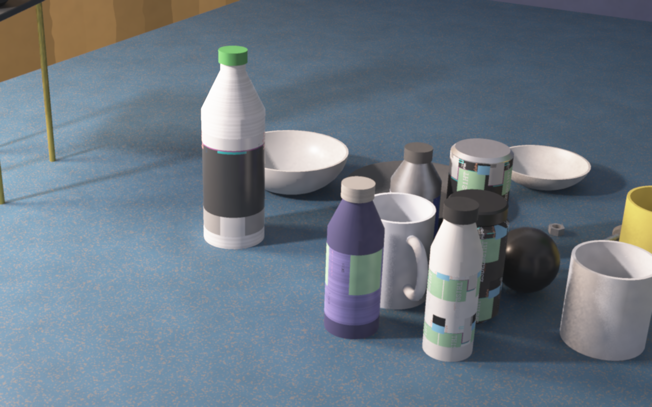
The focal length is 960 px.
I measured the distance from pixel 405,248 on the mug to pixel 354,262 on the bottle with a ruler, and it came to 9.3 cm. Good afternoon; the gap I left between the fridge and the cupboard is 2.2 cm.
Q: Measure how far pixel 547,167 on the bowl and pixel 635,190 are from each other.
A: 30.1 cm
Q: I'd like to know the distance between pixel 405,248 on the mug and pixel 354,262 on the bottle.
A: No need to estimate: it's 9.3 cm.
